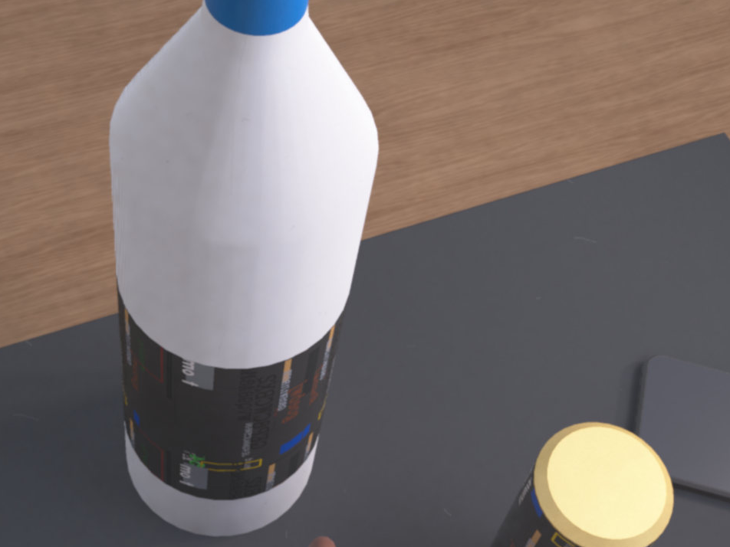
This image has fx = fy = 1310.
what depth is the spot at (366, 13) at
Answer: ~205.5cm
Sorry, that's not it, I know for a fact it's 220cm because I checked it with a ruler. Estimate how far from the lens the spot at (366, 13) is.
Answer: 220cm
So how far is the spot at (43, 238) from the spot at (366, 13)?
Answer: ~68.8cm
